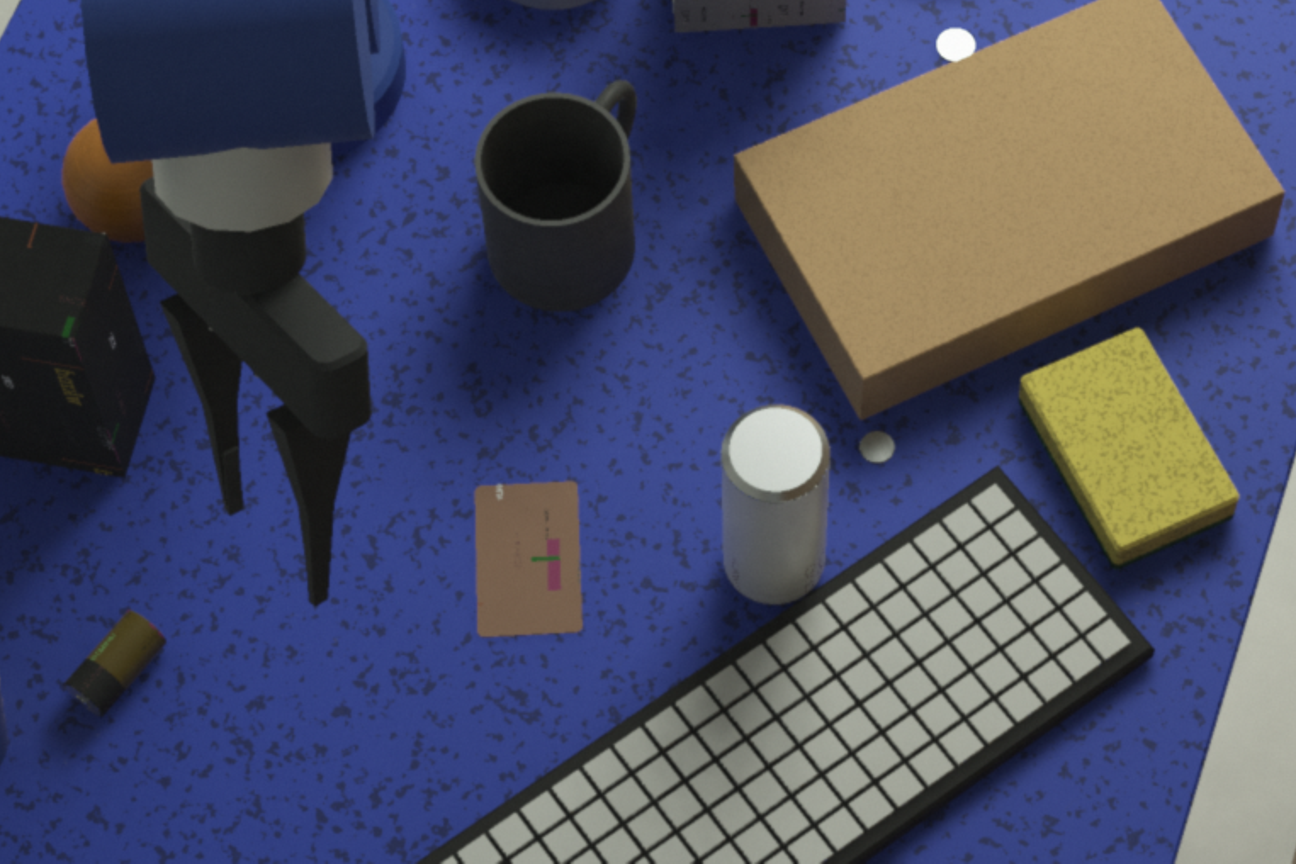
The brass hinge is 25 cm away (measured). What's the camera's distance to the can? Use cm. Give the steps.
Physical size ≈ 5.1 cm
Edge pixels: (722, 504), (826, 504)
Size in the image = 826 - 722 = 104 px
Focal length ≈ 3480 px
Depth = focal length · physical size / size in the image = 3480 · 5.1 / 104 = 170.7 cm
